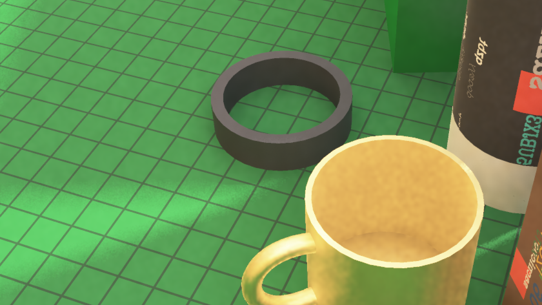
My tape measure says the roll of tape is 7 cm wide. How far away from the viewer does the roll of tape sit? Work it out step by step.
Real size = 7.0 cm (given)
Edge pixels: (212, 110), (351, 110)
Size in the image = 351 - 212 = 139 px
Focal length: about 810 px
Depth = focal length * real size / size in the image = 810 * 7.0 / 139 = 40.8 cm
